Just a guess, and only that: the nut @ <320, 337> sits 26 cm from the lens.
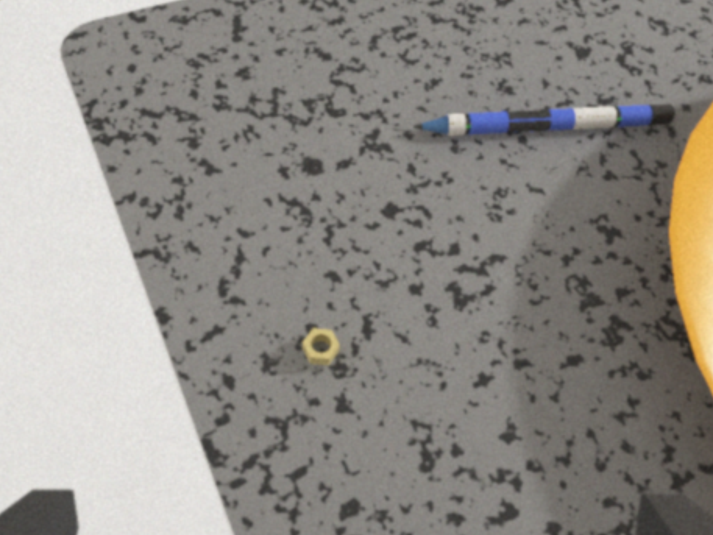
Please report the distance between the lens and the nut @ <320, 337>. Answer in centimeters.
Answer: 21.6 cm
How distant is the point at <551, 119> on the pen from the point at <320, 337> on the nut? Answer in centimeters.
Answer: 12.2 cm
